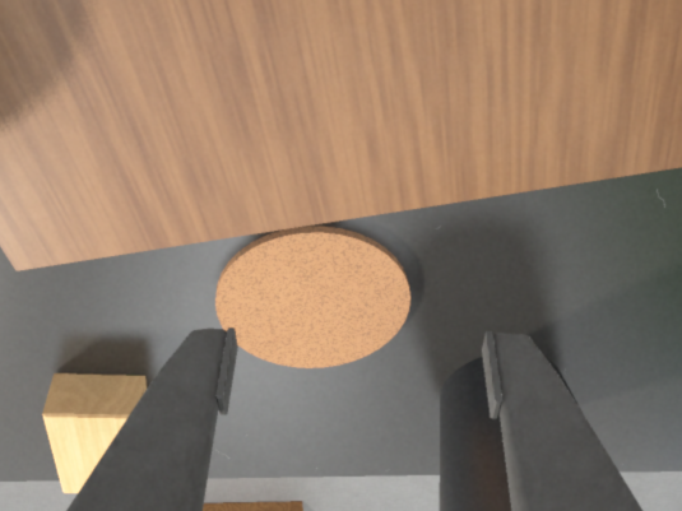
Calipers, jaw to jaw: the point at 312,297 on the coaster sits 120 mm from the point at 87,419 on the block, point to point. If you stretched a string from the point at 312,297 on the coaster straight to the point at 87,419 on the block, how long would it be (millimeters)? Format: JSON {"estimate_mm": 120}
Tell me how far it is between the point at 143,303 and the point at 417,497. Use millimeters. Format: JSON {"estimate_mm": 2024}
